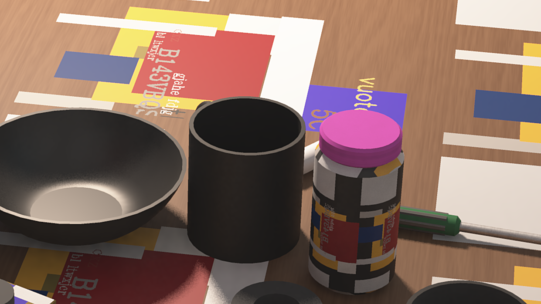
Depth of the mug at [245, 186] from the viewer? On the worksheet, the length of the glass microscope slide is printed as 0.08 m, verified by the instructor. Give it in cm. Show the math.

Physical span ≈ 8.1 cm
Edge pixels: (188, 178), (302, 180)
Apparent span = √((302 - 188)² + (180 - 178)²) = 114 px
Focal length ≈ 2000 px
Depth = focal length · physical span / apparent span = 2000 · 8.1 / 114 = 142.1 cm
